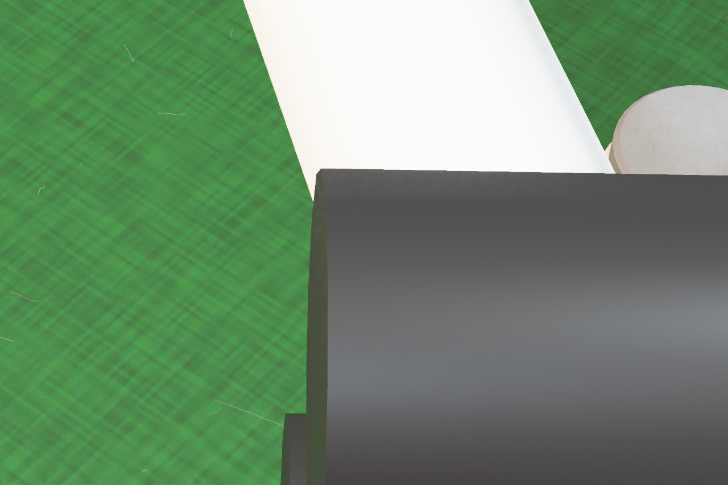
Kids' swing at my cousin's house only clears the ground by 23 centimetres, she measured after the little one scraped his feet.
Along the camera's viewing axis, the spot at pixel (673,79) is 95.2 centimetres out.
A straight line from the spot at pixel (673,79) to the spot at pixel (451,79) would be 49.8 centimetres long.
